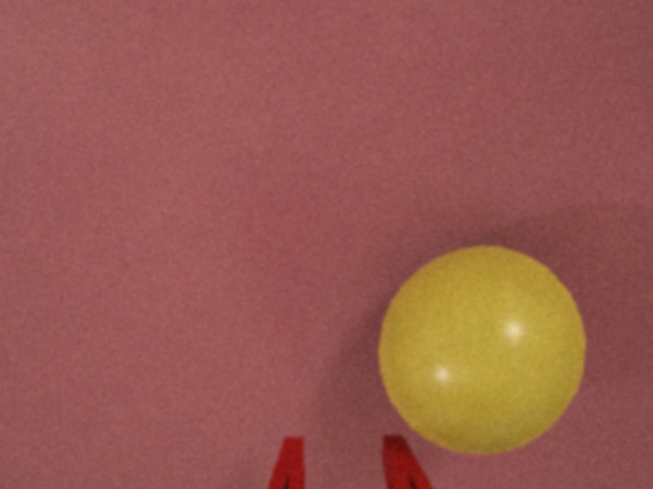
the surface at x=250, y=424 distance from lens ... 15.2 cm.
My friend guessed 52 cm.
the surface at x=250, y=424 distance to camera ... 15.2 cm.
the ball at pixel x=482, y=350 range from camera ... 10.2 cm.
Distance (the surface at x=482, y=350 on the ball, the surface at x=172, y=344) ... 7.6 cm.
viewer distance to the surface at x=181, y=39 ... 11.6 cm.
